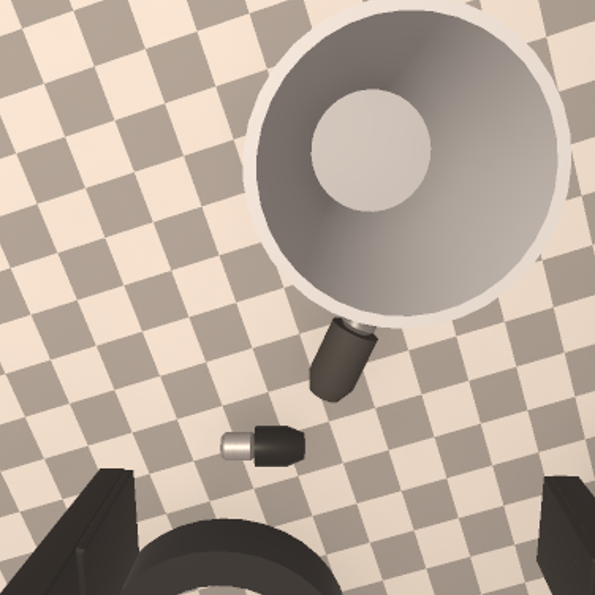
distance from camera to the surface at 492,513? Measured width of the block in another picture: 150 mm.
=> ~299 mm
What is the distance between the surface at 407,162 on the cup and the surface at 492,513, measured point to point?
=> ~157 mm
